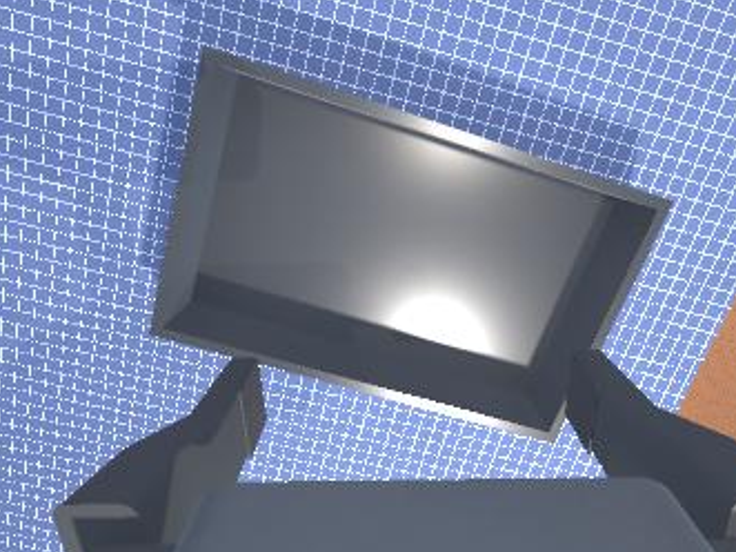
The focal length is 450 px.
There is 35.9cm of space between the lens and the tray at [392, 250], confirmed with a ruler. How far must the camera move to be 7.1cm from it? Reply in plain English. Going by the figure you gave, it's 28.8cm.
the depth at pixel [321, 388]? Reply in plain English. 40.4cm.
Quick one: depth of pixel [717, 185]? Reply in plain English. 34.3cm.
